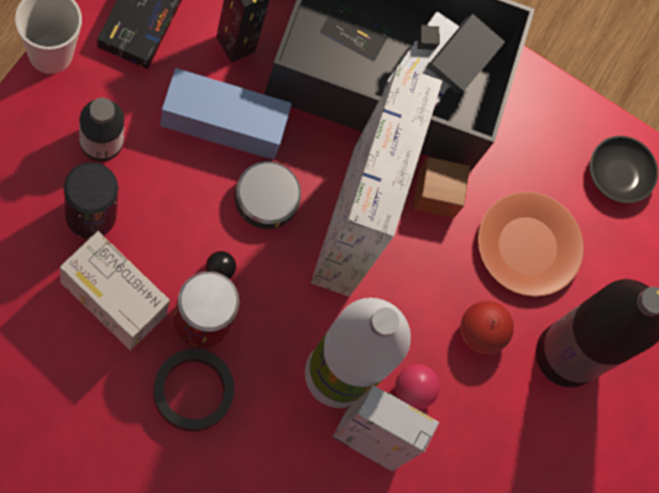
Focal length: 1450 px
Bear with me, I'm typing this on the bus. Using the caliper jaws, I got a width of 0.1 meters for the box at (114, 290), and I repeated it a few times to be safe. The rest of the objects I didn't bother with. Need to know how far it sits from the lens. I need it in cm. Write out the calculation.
Actual span ≈ 10.0 cm (as stated)
Endpoints: (92, 311), (135, 267)
Span in pixels = √((135 − 92)² + (311 − 267)²) = 62 px
Distance from the camera = focal length × actual span ÷ span in pixels = 1450 × 10.0 ÷ 62 = 233.9 cm
